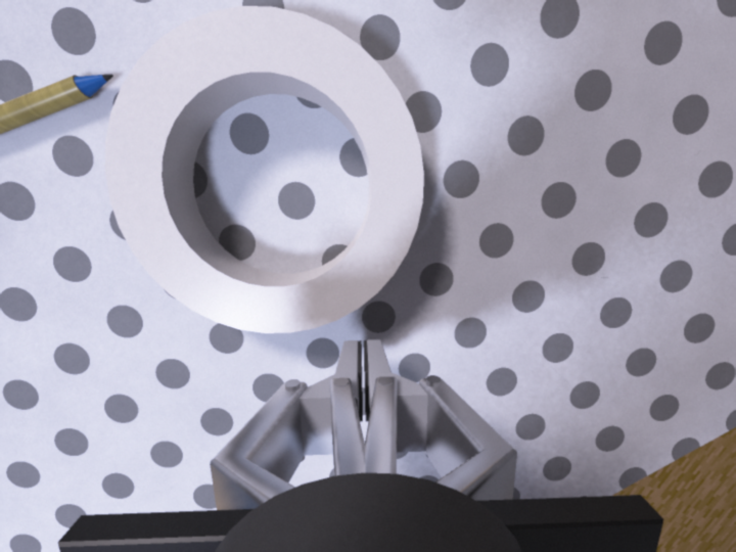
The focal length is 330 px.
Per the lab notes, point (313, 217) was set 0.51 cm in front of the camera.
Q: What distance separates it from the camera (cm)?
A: 0.51 cm can't be right. It looks like about 15 cm.
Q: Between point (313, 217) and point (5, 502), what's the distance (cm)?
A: 22 cm
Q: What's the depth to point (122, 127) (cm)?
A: 11 cm
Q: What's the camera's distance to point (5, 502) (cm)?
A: 17 cm
